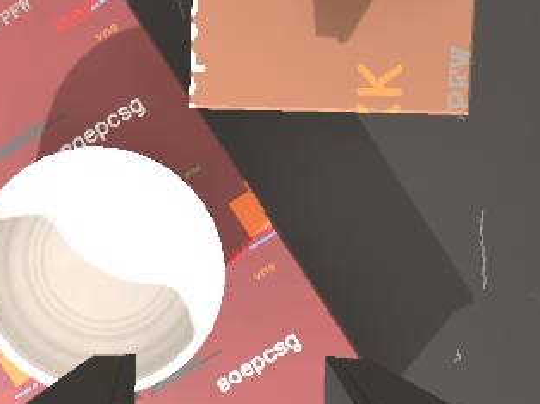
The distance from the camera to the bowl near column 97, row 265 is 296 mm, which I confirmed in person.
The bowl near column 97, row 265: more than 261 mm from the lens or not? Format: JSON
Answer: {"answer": true}
